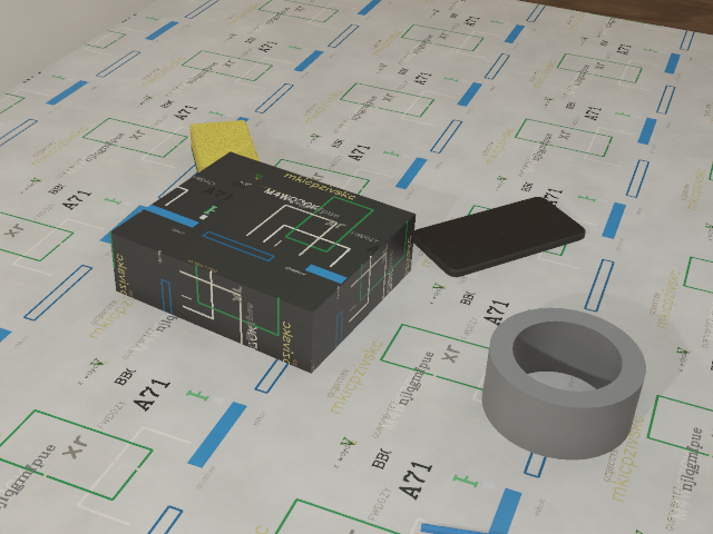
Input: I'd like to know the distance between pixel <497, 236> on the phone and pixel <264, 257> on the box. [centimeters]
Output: 23.5 centimetres
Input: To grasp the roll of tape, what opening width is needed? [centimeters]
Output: 10.3 centimetres
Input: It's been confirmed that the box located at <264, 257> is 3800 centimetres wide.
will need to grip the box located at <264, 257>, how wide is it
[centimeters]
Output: That 3800 centimetres doesn't fit this picture. I'd estimate 20.1 centimetres.
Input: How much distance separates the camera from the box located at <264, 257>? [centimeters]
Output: 77.9 centimetres
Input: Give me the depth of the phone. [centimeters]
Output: 91 centimetres
